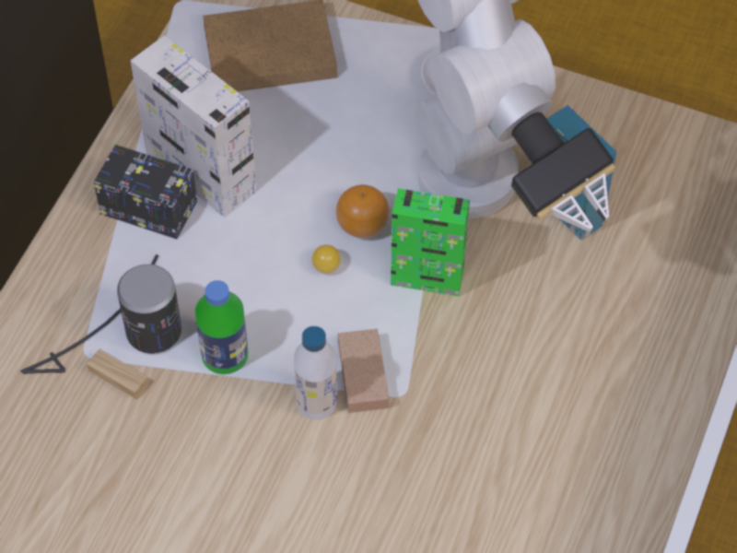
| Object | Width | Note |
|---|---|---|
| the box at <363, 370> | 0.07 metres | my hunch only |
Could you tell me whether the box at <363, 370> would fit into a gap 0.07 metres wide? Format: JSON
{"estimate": true}
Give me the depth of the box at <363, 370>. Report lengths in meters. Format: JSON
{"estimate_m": 2.32}
